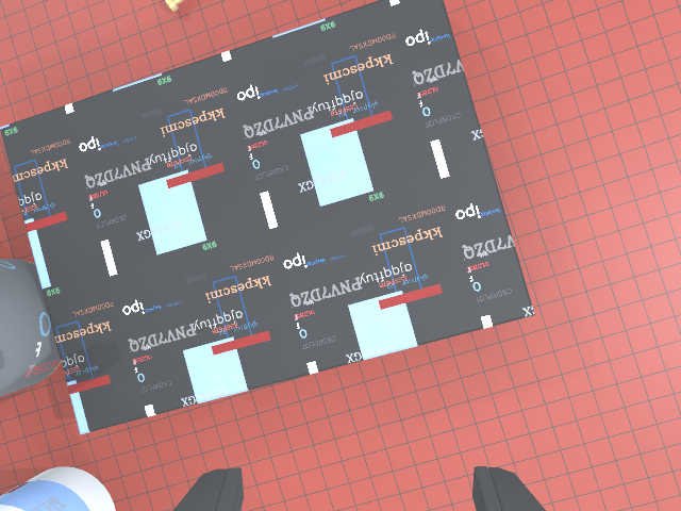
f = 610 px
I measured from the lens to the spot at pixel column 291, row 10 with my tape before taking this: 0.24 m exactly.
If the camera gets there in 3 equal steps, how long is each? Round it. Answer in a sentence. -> It works out to 0.08 m.
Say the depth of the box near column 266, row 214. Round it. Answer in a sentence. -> Relative to the camera, the box near column 266, row 214 sits at a depth of 0.21 m.
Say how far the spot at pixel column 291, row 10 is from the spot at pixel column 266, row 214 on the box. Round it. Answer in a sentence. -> A string stretched from the spot at pixel column 266, row 214 on the box to the spot at pixel column 291, row 10 would measure 0.09 m.
